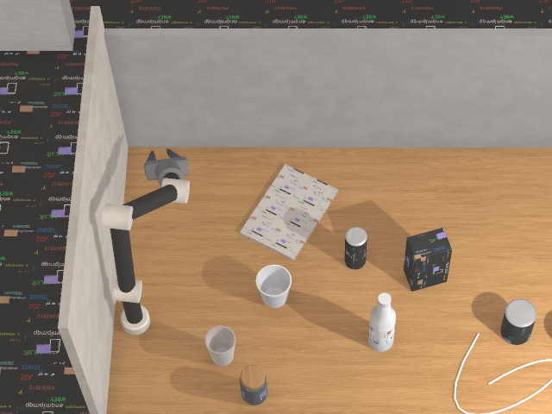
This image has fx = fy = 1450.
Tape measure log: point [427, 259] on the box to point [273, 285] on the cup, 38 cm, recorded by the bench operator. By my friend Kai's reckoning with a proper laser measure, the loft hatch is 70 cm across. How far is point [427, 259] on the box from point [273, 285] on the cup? 38 cm
